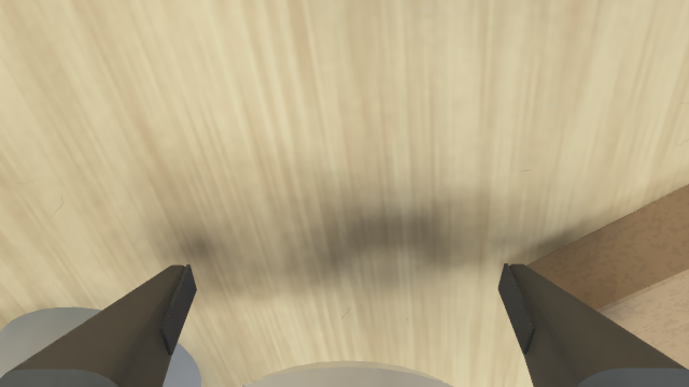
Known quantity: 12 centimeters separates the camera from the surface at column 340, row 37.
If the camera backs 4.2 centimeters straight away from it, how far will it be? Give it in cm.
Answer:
16.2 centimeters
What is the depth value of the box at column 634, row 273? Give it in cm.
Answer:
about 14 centimeters
